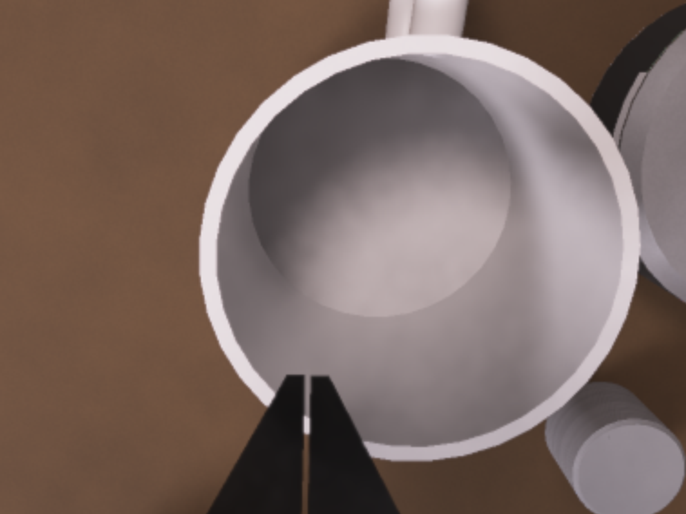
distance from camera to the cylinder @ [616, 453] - 21 cm
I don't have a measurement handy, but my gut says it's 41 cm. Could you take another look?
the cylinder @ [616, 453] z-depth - 21 cm
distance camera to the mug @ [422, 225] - 21 cm
